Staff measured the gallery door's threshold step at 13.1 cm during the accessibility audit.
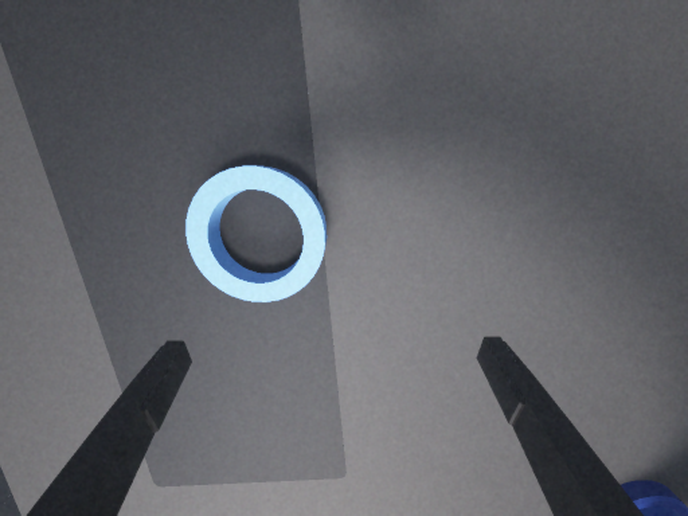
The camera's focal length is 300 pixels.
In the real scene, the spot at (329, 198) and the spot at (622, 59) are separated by 23.8 cm, point to point.
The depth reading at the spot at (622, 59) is 22.1 cm.
